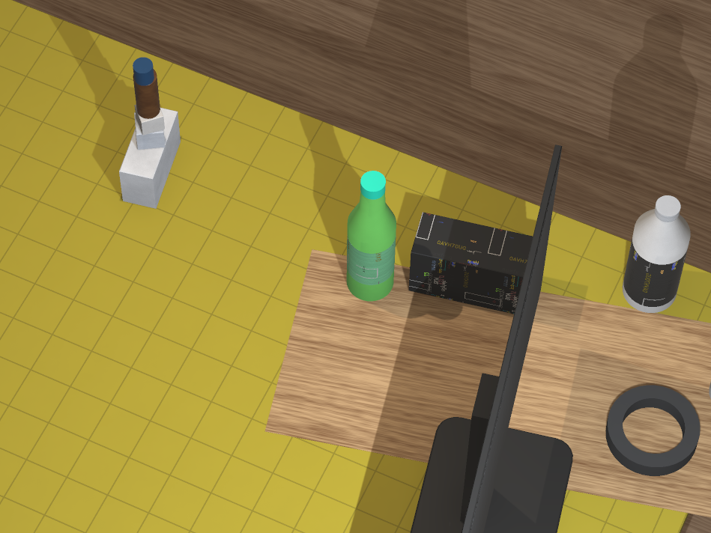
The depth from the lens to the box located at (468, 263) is 2.98 m.
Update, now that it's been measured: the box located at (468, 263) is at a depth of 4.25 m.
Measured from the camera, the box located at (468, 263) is 4.25 m away.
